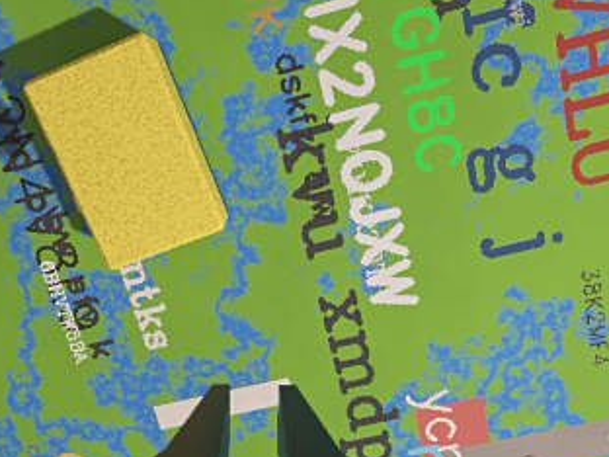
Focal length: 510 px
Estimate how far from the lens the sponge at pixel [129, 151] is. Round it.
~21 centimeters
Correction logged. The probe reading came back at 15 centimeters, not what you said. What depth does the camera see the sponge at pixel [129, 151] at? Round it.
15 centimeters
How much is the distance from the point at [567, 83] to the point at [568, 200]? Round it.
~4 centimeters
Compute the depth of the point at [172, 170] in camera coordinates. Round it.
~15 centimeters
